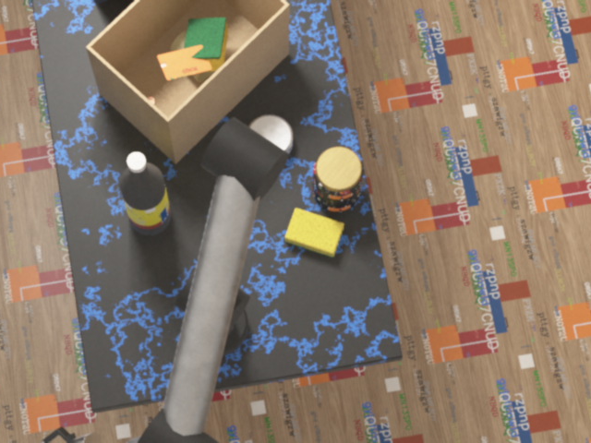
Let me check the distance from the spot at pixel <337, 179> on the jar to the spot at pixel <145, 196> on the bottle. ~34 centimeters
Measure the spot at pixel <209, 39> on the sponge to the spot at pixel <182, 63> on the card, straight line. Roughly 7 centimeters in a straight line.
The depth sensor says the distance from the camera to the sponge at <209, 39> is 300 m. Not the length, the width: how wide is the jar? Around 8 centimeters, I'd say.
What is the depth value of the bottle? Approximately 283 centimeters.
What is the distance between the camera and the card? I'd say 297 centimeters.
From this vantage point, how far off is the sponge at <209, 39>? Roughly 301 centimeters. The 300 m figure must have the wrong number or unit.
